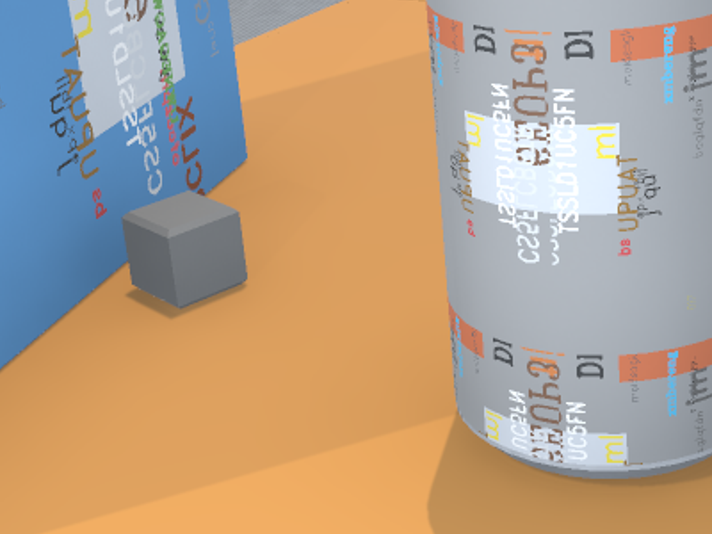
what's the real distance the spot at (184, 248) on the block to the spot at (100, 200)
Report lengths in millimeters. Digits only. 29
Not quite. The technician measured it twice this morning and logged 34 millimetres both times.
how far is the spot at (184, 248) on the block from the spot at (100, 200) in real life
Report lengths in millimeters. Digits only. 34
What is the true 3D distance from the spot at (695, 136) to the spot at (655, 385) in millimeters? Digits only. 47
